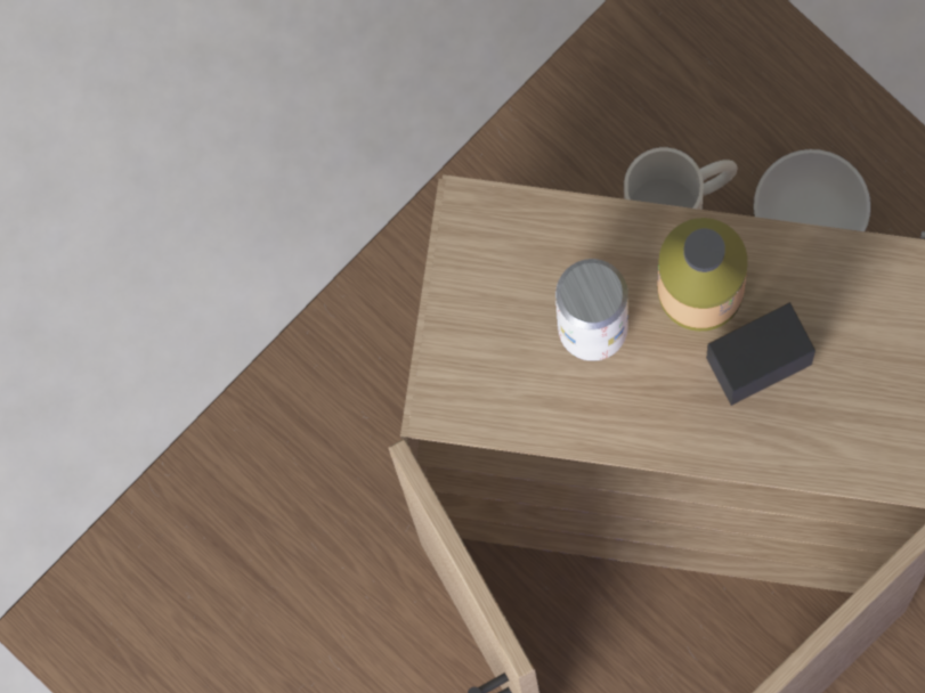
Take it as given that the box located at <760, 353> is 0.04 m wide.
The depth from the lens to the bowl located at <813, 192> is 3.16 m.
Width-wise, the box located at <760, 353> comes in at 0.04 m.
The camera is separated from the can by 2.58 m.
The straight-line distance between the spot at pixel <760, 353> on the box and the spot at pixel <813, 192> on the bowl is 0.54 m.
